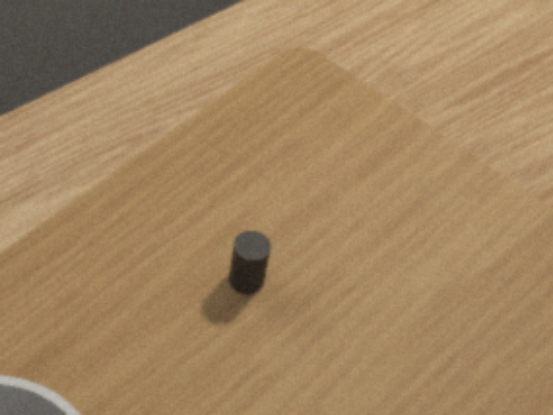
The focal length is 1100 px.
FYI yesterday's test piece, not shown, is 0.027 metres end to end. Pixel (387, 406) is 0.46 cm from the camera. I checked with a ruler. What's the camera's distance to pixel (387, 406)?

Roughly 0.46 metres. The 0.46 cm figure must have the wrong number or unit.

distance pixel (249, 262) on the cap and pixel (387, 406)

0.082 metres

